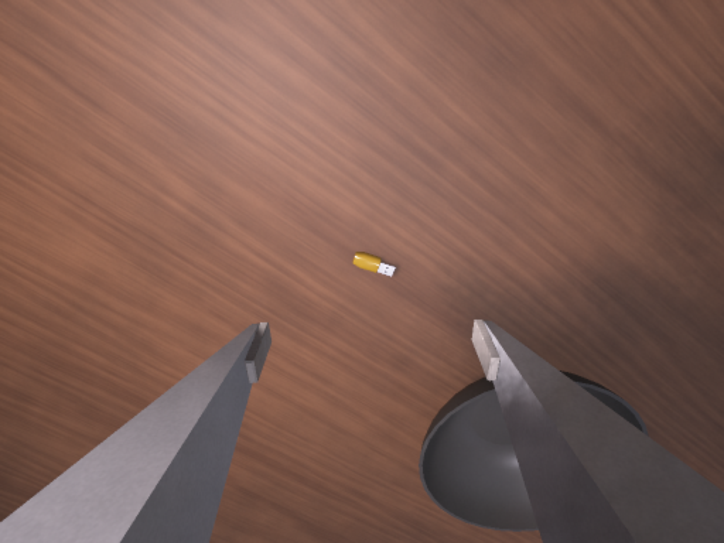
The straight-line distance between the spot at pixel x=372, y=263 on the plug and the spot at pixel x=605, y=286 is 18 centimeters.
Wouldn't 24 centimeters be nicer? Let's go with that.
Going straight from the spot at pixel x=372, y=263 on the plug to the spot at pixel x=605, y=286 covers 18 centimeters.
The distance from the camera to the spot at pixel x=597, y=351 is 33 centimeters.
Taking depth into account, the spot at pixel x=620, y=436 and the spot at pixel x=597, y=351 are 31 centimeters apart.
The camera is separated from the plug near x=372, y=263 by 29 centimeters.
